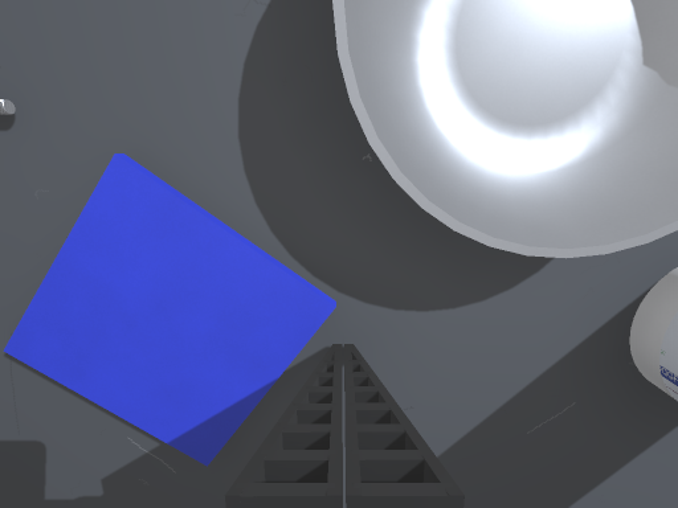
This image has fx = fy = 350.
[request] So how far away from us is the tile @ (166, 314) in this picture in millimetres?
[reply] 145 mm
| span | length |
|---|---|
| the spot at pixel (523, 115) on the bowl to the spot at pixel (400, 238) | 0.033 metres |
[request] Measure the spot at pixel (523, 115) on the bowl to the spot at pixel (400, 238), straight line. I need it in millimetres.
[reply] 33 mm
